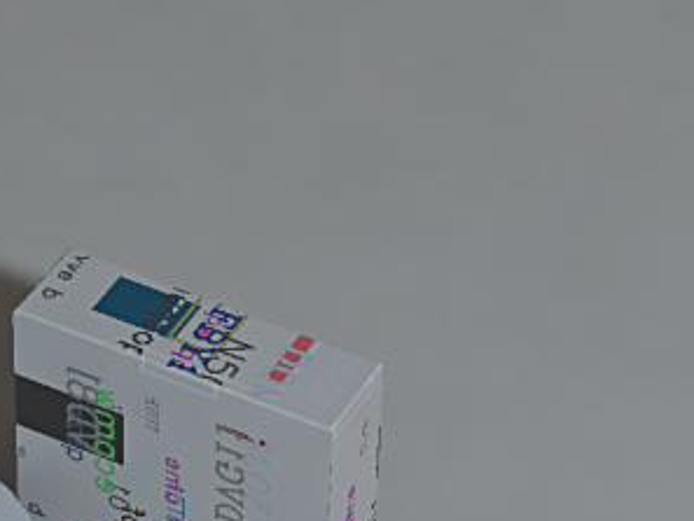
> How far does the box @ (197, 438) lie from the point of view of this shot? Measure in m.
About 0.987 m.
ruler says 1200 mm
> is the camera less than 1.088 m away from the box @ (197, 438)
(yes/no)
No.
